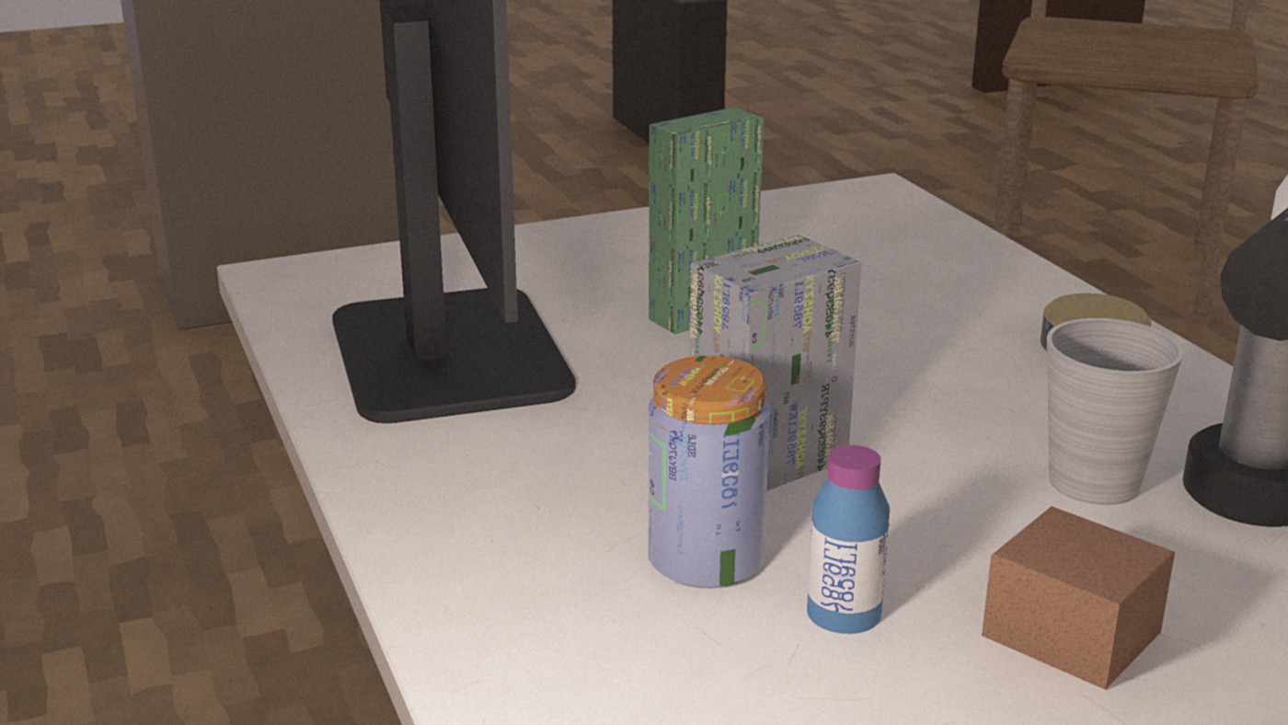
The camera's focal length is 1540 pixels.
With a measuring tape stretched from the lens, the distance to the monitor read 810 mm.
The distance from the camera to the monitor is 810 mm.
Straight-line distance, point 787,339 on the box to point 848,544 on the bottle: 146 mm.
